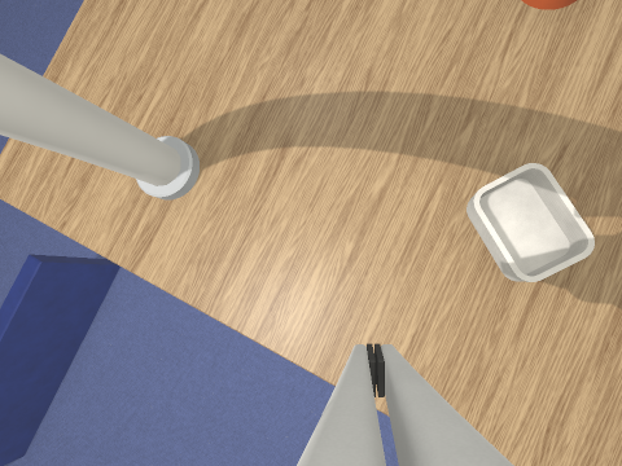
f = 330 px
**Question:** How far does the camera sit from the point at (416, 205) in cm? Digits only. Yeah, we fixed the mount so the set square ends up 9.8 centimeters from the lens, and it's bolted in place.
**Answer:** 40.3

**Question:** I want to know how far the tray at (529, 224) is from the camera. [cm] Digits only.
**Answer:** 36

